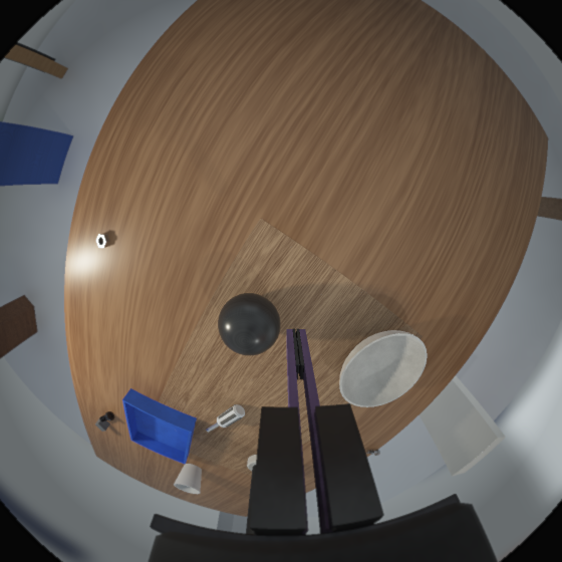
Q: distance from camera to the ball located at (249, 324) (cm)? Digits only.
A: 21
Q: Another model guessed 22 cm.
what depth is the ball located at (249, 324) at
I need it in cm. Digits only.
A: 21
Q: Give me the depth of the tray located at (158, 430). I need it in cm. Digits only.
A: 37.2
